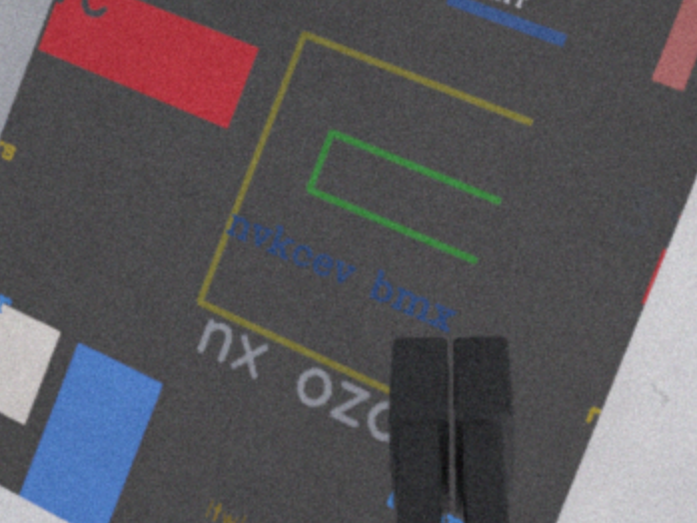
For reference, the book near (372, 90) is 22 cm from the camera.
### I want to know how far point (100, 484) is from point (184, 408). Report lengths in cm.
2.7

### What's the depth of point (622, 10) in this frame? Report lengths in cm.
20.3

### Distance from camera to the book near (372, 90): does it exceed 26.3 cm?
No.

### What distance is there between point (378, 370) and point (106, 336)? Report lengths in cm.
6.4

